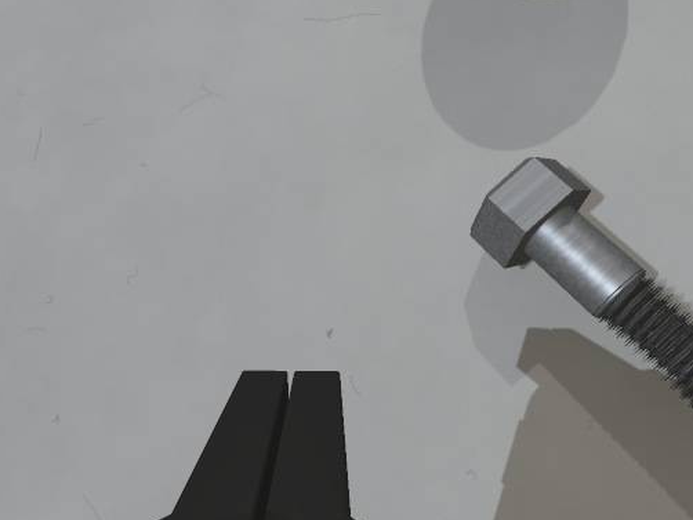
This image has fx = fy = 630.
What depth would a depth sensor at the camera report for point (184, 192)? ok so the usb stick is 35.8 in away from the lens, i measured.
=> 10 in
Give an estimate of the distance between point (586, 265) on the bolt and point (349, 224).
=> 3.3 in
